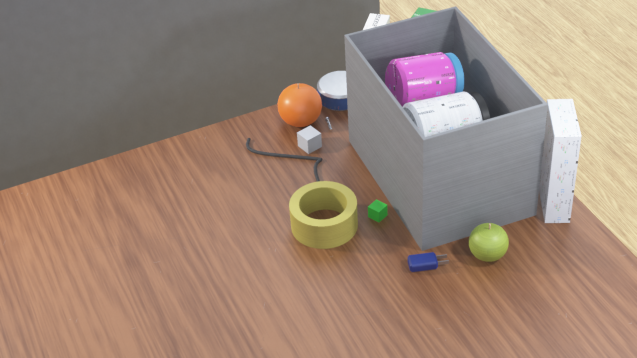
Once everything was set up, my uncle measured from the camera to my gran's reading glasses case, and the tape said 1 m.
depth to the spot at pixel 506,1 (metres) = 3.5
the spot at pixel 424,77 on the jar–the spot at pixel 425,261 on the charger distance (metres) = 0.3
